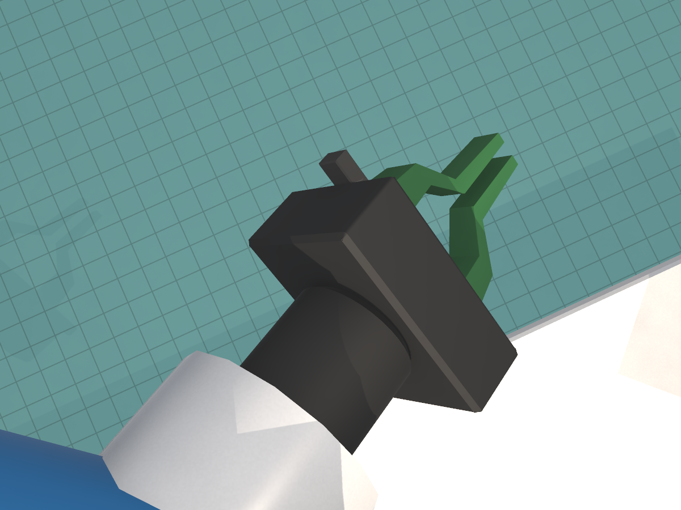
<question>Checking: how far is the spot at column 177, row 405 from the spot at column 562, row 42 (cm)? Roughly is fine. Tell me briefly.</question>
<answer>About 107 cm, straight-line.</answer>
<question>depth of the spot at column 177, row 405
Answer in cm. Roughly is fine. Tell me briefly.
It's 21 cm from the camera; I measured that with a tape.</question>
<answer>Depth: 21 cm.</answer>
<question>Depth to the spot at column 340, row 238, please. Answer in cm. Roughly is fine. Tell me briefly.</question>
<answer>It's 22 cm away.</answer>
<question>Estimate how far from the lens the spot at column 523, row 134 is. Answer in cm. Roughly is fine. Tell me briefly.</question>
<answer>That's 115 cm.</answer>
